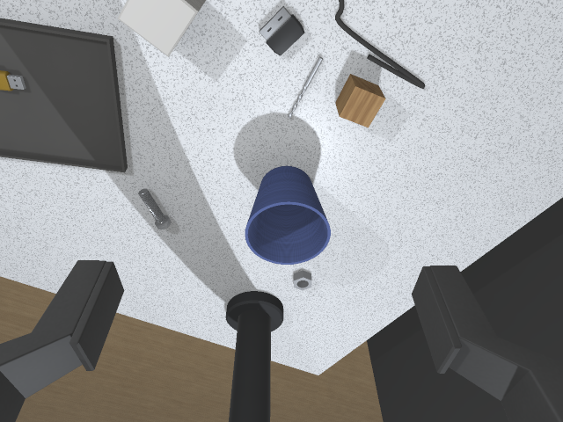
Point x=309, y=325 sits 0.63 m from the camera.
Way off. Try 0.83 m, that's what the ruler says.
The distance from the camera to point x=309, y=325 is 0.83 m.
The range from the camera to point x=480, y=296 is 0.91 m.
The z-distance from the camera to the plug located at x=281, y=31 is 0.44 m.
